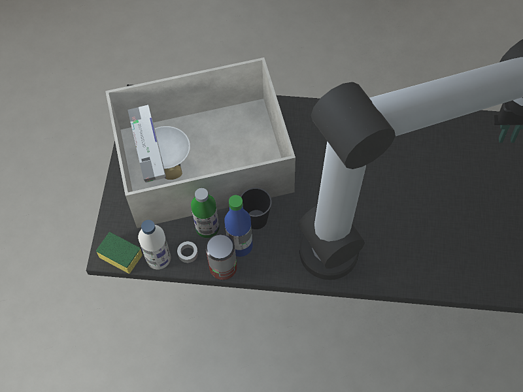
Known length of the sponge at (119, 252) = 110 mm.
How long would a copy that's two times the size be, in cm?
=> 22 centimeters
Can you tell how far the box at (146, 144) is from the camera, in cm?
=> around 224 centimeters
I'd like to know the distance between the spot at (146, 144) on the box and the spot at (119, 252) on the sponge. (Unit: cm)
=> around 31 centimeters
